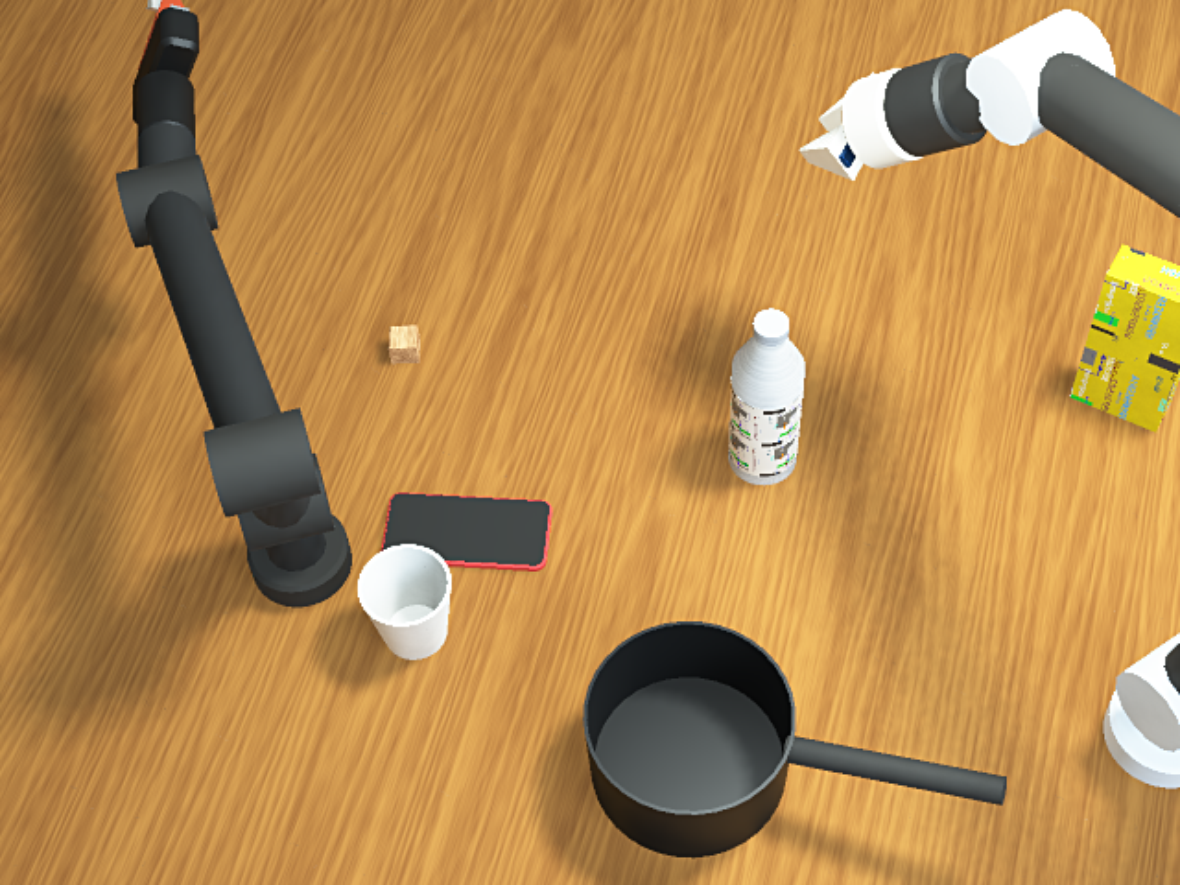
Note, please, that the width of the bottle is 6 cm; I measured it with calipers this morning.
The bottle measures 6 cm across.
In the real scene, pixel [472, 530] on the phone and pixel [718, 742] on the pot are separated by 30 cm, point to point.
